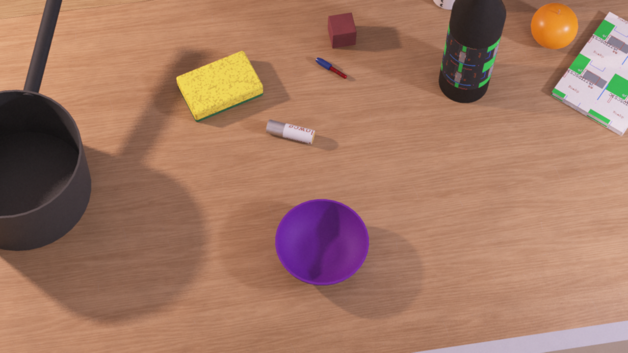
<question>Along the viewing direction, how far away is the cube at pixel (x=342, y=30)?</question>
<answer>1.94 m.</answer>
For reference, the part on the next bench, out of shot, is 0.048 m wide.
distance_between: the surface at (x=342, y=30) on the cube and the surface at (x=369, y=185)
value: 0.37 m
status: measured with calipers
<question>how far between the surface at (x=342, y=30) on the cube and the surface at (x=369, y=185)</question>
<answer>0.37 m.</answer>
